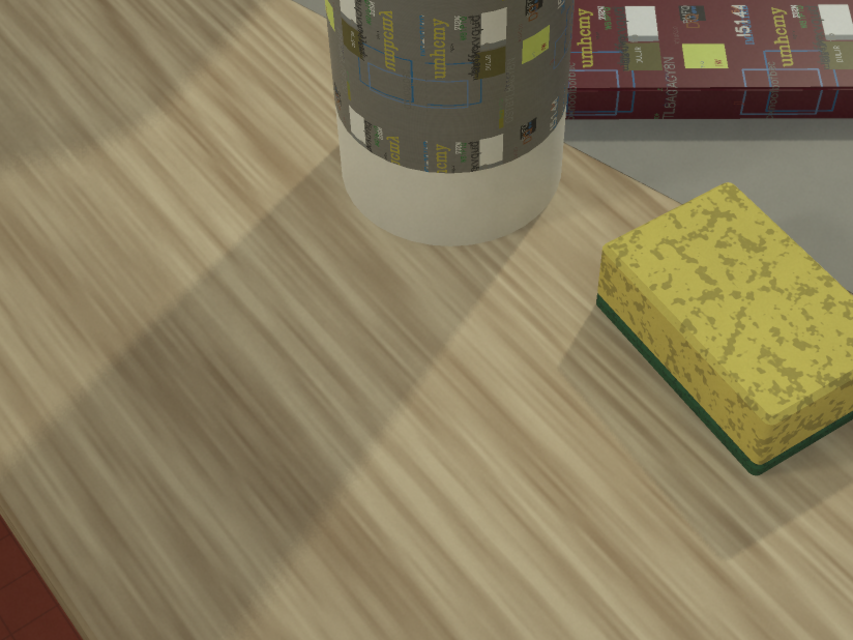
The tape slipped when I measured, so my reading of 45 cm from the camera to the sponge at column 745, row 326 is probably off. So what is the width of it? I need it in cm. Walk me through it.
Depth ~ 48.9 cm
Edge pixels: (672, 387), (813, 258)
Size in pixels = sqrt((813 - 672)**2 + (387 - 258)**2) = 191 px
Focal length ~ 1420 px
Actual size = depth * size in pixels / focal length = 48.9 * 191 / 1420 = 6.6 cm
